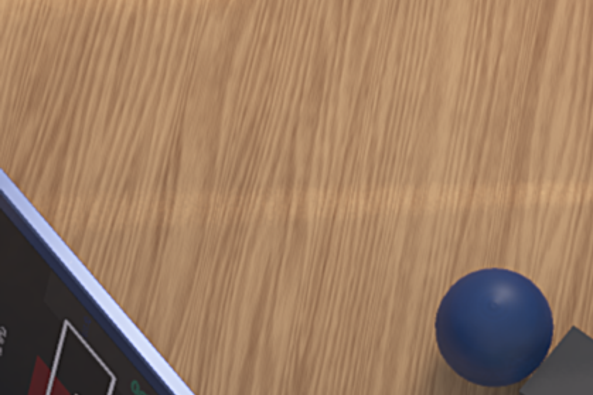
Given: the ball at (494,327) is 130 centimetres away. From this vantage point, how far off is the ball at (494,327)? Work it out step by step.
Distance from the camera = 130.0 cm (from the question)
Answer: 130.0 cm
